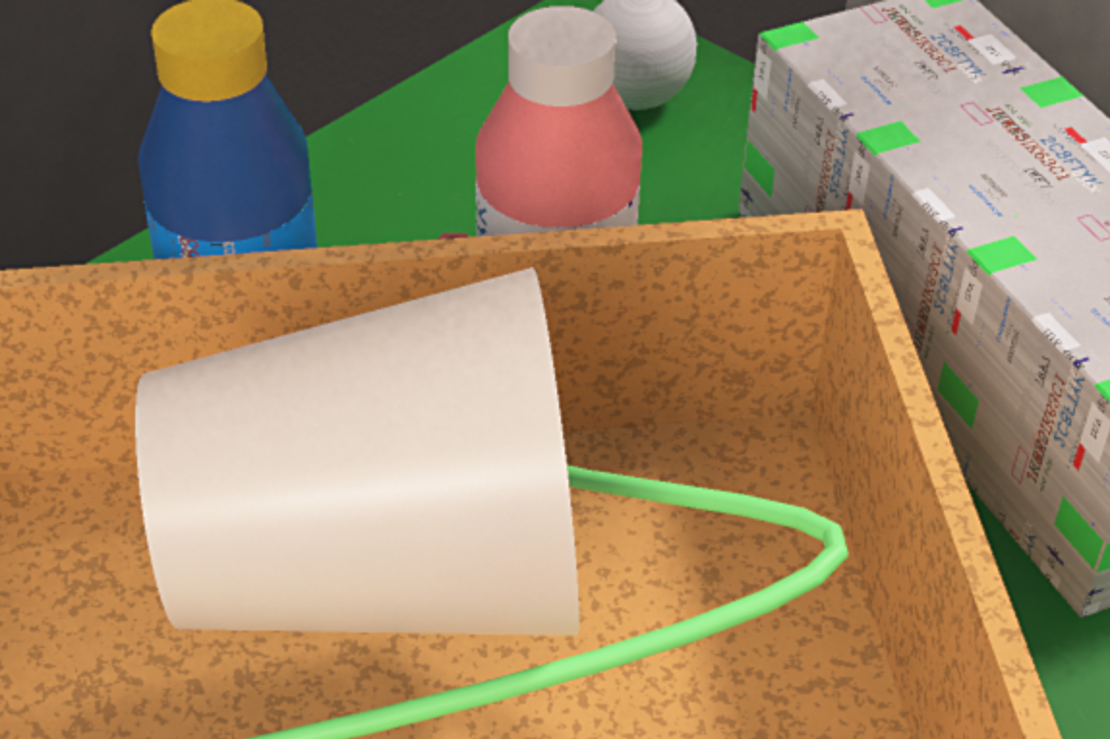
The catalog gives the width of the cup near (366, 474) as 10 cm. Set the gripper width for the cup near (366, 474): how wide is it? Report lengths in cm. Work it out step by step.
Actual size ≈ 10.0 cm (as stated)
There's nothing to calculate: the width is 10.0 cm.
